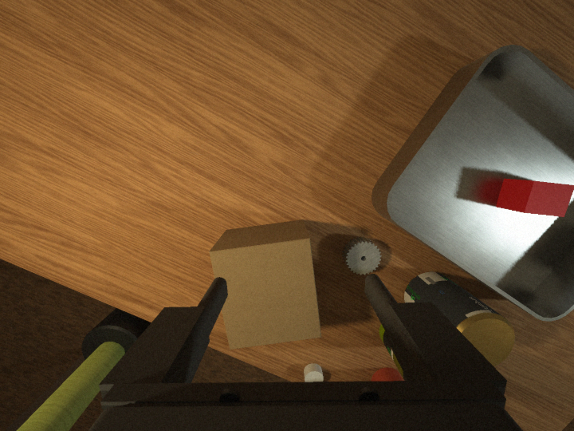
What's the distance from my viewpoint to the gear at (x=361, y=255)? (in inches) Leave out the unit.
13.3
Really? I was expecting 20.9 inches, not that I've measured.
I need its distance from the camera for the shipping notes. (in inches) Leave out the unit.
13.3
